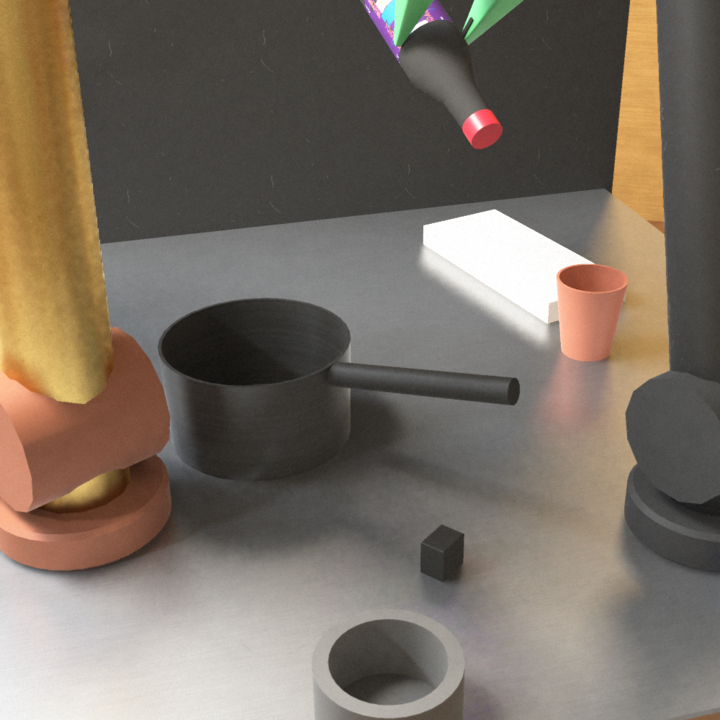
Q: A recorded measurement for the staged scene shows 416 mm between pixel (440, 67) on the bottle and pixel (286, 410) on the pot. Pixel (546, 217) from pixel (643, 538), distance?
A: Straight line: 888 mm.
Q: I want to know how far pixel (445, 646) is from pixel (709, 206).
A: 438 mm
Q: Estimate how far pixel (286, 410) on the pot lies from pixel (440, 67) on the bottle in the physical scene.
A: It comes to 416 mm.
